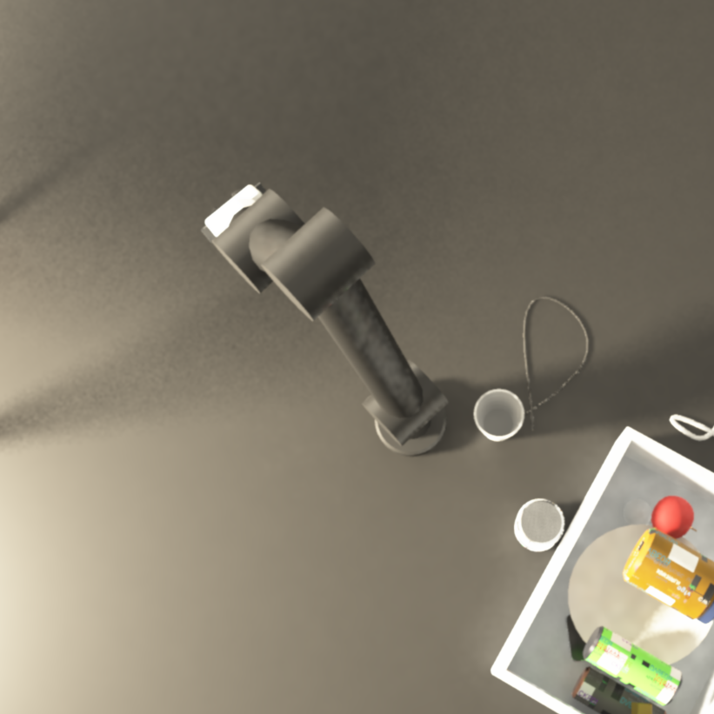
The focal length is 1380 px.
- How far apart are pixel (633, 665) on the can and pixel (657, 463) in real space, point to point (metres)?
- Approximately 0.31m
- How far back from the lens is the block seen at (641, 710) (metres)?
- Approximately 1.99m
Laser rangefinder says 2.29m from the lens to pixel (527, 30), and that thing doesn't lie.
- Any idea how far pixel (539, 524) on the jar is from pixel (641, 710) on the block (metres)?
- Approximately 0.3m
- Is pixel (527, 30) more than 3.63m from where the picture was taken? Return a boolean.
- False
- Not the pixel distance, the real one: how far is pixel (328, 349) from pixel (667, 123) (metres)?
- Approximately 0.66m
